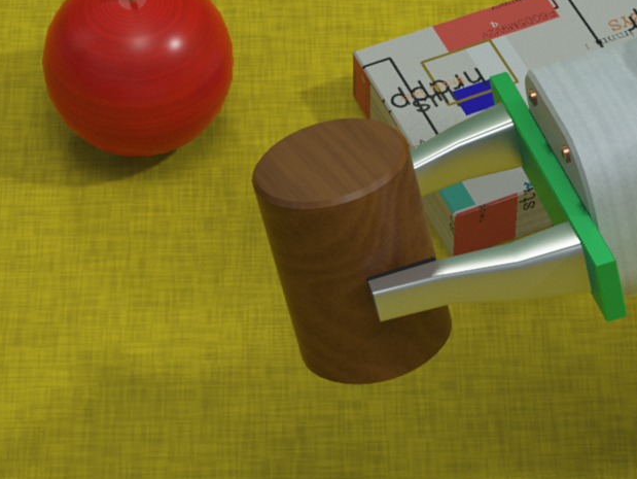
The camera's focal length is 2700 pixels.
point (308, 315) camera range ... 29.5 inches
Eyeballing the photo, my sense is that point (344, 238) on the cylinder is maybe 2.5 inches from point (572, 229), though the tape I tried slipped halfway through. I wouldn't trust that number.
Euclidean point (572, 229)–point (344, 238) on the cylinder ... 2.4 inches
